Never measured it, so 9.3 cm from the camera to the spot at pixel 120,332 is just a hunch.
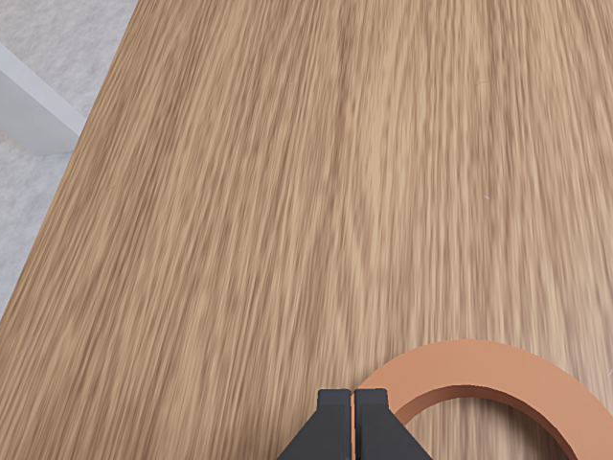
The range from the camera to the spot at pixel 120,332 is 28.5 cm.
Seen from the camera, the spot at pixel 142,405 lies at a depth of 25.7 cm.
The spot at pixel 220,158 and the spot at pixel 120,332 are 11.9 cm apart.
